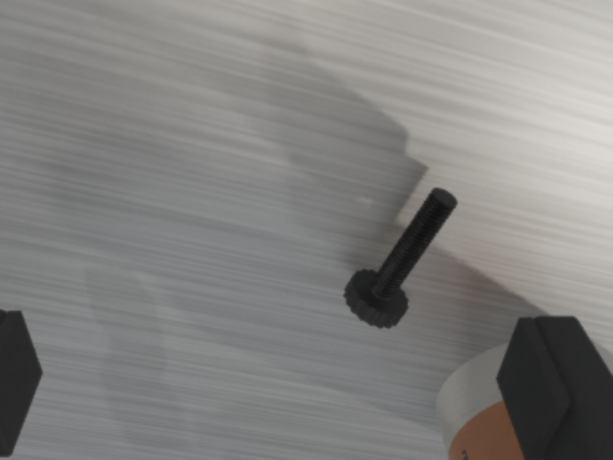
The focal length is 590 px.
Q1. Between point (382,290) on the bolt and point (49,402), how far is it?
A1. roughly 10.3 centimetres

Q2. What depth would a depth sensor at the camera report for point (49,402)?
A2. roughly 16.8 centimetres

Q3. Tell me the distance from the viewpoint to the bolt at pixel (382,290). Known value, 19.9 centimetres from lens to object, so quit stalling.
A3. 19.9 centimetres

